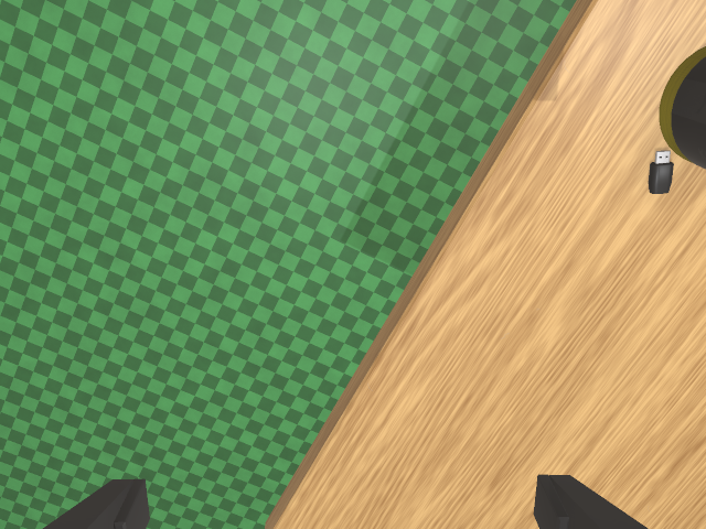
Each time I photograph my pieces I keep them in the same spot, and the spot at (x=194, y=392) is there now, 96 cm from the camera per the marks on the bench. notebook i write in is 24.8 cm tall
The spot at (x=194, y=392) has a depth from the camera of 96 cm.
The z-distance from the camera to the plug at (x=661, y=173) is 28.2 cm.
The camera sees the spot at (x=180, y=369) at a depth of 94.5 cm.
